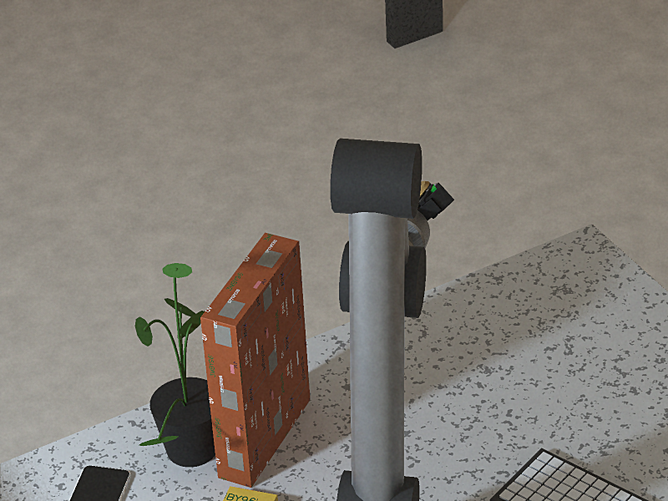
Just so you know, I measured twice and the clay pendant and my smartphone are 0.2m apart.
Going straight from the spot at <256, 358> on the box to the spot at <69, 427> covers 1.3m.
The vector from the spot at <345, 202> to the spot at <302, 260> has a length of 2m.
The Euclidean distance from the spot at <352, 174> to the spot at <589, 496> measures 0.7m.
